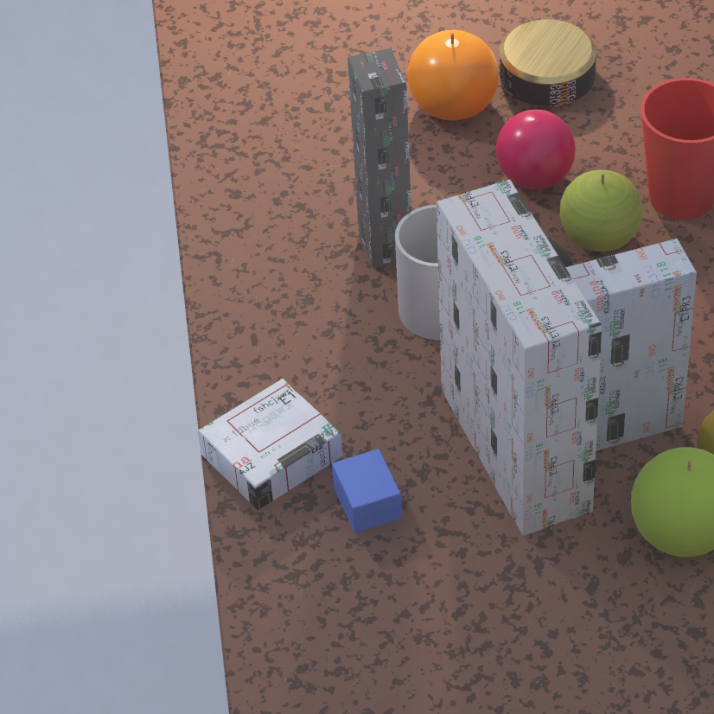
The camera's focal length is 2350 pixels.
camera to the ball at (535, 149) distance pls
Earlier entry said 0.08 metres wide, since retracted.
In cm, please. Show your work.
Physical size ≈ 6.5 cm
Edges: (496, 149), (575, 149)
Apparent size = 575 - 496 = 79 px
Depth = focal length × physical size / apparent size = 2350 × 6.5 / 79 = 193.4 cm
